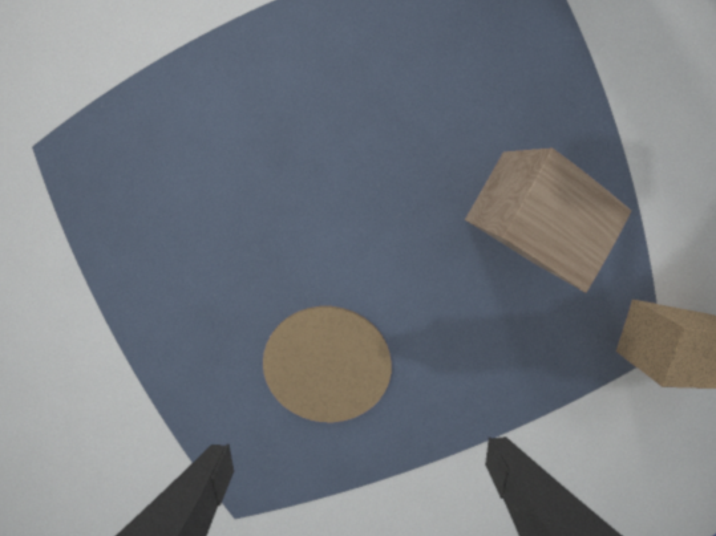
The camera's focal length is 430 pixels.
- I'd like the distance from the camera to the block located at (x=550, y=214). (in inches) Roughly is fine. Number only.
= 8
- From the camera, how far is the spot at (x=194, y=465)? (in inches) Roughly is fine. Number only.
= 6
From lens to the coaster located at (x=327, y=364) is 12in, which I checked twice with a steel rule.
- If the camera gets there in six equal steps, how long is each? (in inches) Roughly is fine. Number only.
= 2
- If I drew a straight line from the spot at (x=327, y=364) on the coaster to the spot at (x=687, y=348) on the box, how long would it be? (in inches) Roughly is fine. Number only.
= 10
